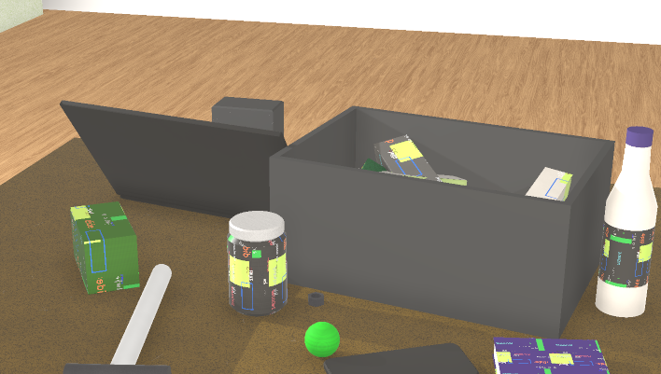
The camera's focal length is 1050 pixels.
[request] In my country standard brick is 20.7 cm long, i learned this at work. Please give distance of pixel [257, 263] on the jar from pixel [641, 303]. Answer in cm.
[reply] 47.3 cm
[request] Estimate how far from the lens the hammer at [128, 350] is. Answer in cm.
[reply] 114.5 cm
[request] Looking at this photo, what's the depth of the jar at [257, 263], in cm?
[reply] 124.3 cm
